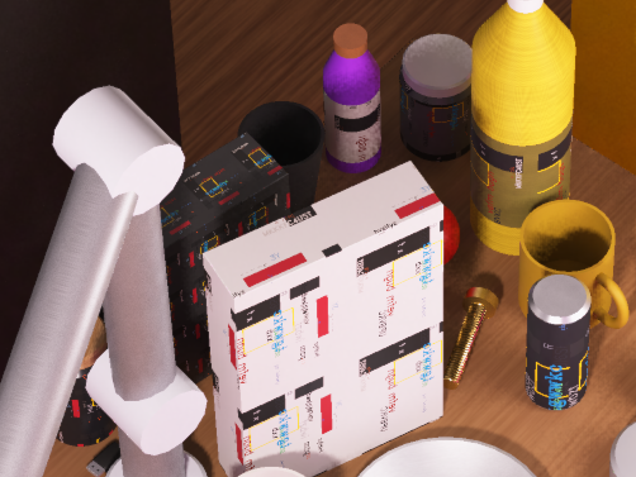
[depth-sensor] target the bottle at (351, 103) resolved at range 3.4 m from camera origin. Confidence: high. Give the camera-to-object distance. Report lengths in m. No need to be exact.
3.4

